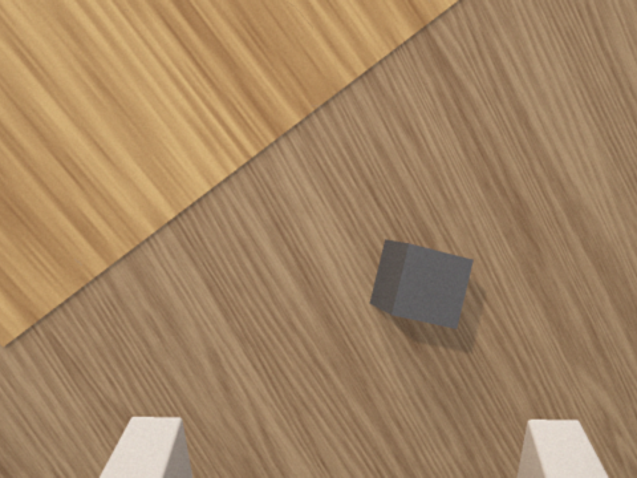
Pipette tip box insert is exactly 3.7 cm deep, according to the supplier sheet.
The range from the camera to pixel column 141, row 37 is 21.8 cm.
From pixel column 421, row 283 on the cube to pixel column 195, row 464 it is 10.4 cm.
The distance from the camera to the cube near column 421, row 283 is 22.1 cm.
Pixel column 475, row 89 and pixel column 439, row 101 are 1.6 cm apart.
